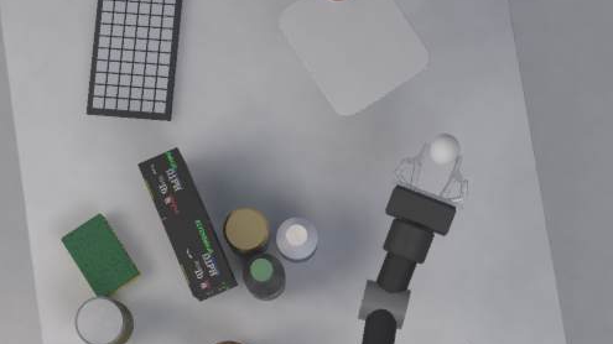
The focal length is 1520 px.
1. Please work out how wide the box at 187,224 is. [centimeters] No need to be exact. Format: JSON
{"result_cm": 6}
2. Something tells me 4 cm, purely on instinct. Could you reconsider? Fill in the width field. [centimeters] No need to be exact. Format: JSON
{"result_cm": 6}
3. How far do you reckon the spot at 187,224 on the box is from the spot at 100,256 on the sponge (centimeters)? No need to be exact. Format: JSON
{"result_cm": 18}
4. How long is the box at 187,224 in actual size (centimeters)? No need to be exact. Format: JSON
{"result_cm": 22}
